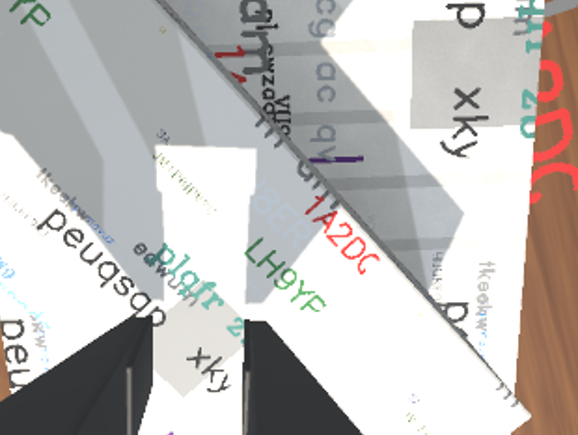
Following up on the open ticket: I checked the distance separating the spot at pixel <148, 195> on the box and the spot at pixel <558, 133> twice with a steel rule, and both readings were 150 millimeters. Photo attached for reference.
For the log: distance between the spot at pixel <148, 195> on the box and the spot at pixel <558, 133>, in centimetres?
From what you told me, 15 cm.
